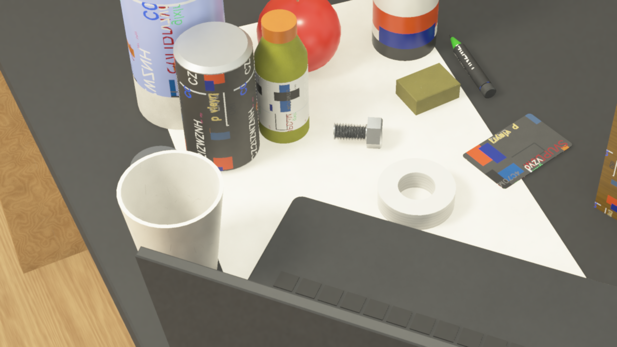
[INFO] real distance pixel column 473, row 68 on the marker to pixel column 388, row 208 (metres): 0.201
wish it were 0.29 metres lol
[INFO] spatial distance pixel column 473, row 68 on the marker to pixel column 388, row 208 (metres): 0.201
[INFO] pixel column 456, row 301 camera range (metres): 0.936
